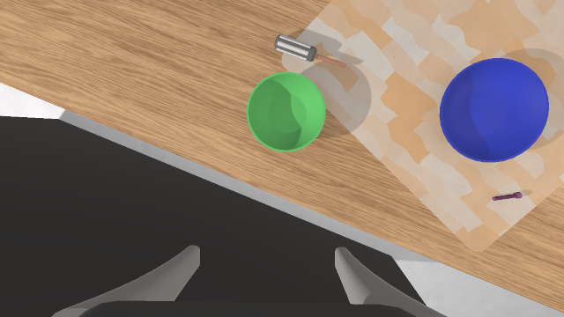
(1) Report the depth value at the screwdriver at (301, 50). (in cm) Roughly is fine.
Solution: 39
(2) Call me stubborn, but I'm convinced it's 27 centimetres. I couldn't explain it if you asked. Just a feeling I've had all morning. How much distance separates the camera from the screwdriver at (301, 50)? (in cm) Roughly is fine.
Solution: 39
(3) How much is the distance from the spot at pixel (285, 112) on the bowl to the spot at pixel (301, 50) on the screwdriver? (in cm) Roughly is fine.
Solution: 9
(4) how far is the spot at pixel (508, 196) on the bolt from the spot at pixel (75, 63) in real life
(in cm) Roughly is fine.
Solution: 69
